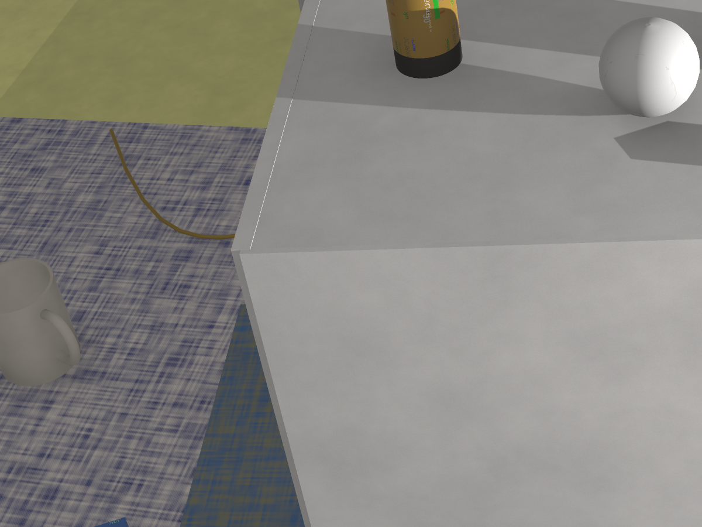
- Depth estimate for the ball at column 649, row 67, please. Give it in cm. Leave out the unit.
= 79.5
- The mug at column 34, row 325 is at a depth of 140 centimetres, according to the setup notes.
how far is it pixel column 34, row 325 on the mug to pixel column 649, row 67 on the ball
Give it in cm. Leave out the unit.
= 77.6
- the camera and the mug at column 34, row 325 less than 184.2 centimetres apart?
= Yes
